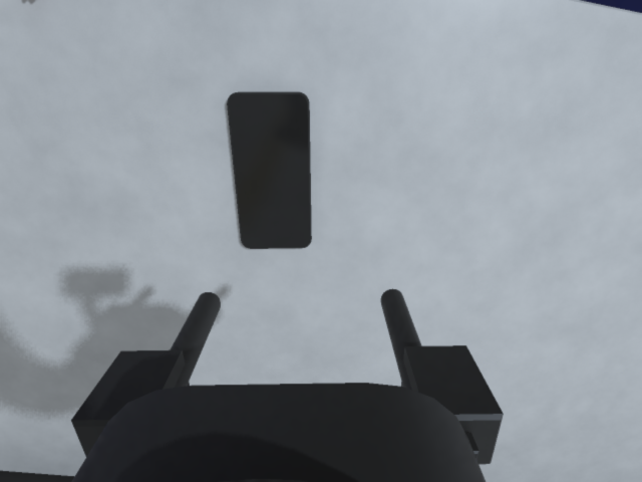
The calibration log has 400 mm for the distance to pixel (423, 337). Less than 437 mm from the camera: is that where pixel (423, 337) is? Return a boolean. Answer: true
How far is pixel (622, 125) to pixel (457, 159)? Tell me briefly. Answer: 139 mm
